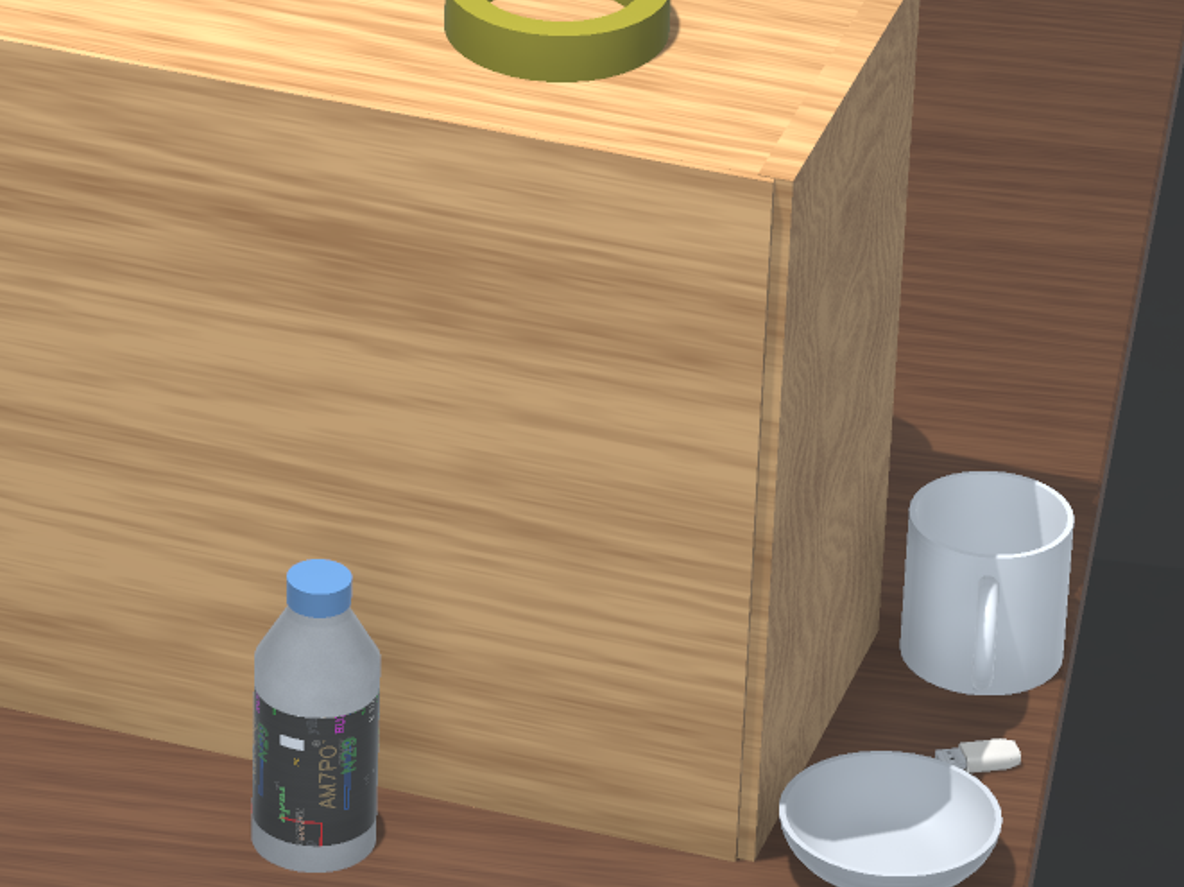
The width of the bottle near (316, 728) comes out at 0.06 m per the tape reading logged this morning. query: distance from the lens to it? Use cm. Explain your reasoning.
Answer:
Real size = 6.0 cm, as given
Edge pixels: (255, 715), (378, 715)
Size in pixels = 378 - 255 = 123 px
Focal length ~ 8000 px
Distance = focal length * real size / size in pixels = 8000 * 6.0 / 123 = 390.2 cm
